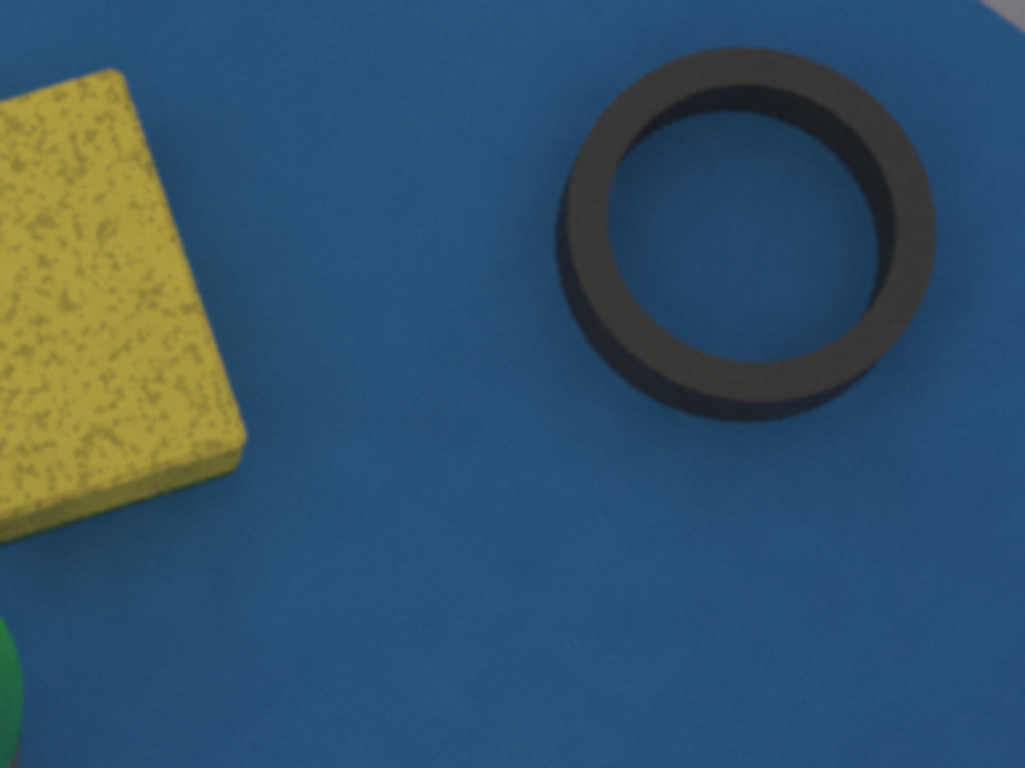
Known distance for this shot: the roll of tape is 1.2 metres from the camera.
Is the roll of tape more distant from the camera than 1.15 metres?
yes
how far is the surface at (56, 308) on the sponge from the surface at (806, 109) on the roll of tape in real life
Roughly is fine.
0.22 metres
